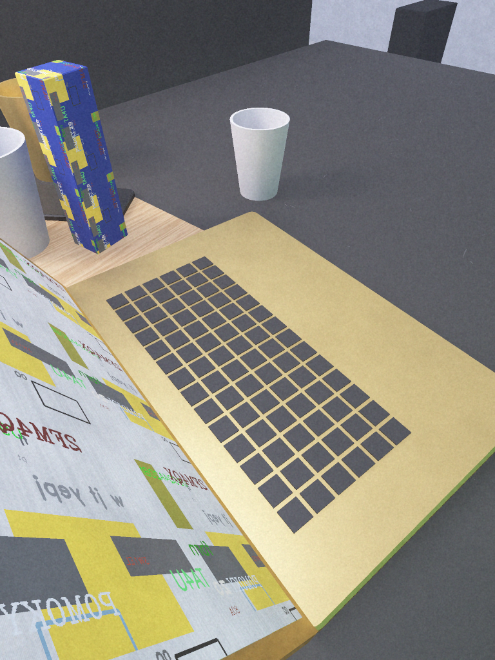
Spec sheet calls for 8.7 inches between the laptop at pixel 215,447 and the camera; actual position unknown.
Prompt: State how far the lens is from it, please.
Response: 11.6 inches.

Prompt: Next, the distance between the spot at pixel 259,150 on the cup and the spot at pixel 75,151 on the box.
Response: 8.1 inches.

